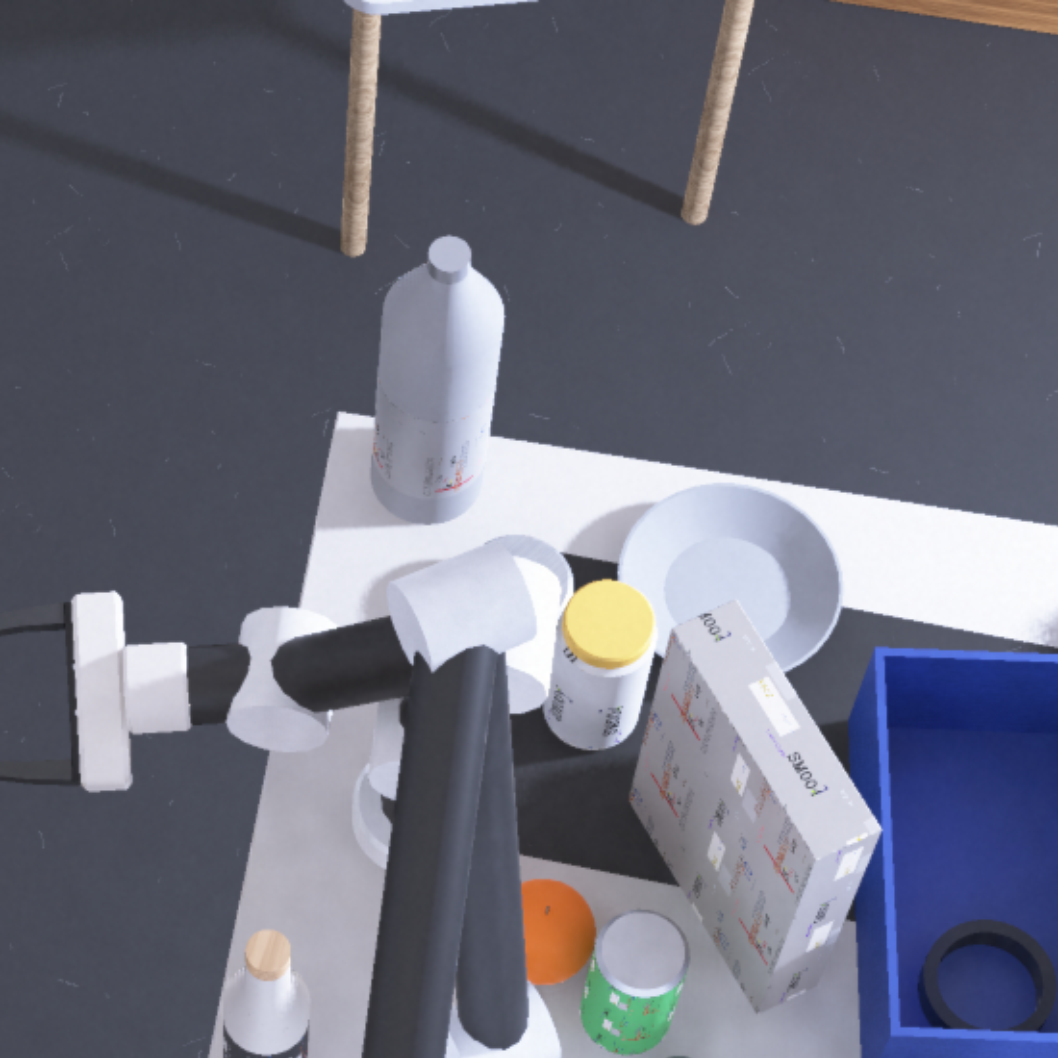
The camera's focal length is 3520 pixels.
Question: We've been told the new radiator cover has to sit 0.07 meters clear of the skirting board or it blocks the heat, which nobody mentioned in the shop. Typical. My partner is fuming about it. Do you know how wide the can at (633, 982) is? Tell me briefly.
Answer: I'd put it at 0.06 meters.

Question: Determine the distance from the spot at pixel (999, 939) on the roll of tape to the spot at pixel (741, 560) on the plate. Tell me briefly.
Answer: Looks like 0.36 meters.

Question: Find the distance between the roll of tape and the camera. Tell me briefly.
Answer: The depth is 2.56 meters.

